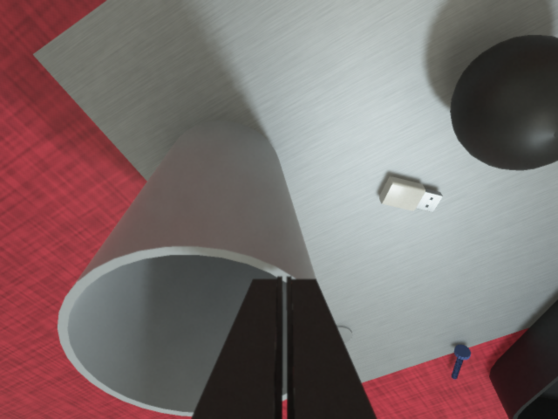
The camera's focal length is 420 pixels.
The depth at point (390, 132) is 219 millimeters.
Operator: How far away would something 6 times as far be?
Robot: That would be 1314 millimeters.
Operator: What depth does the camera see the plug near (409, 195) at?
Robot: Depth: 234 millimeters.
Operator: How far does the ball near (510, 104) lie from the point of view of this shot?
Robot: The camera is 160 millimeters from the ball near (510, 104).
